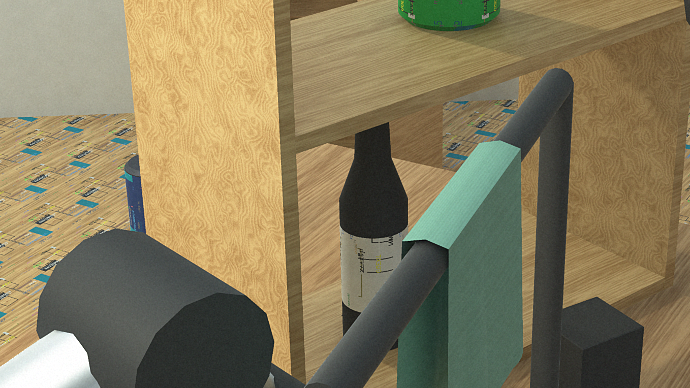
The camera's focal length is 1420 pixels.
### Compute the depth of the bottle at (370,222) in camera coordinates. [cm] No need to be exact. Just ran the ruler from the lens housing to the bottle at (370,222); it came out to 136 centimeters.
136 centimeters from the camera.

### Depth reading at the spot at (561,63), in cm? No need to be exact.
157 centimeters from the camera.

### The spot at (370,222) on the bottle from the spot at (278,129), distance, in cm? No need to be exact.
It comes to 26 centimeters.

